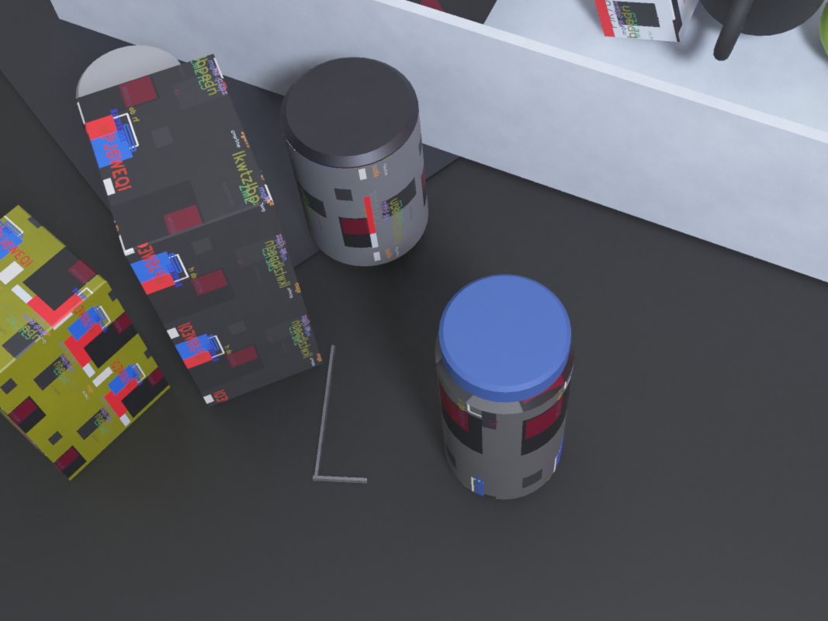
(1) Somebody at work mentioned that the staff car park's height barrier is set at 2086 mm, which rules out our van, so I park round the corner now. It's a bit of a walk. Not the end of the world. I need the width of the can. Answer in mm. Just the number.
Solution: 70
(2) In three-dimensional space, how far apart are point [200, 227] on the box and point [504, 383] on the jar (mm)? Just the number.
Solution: 149
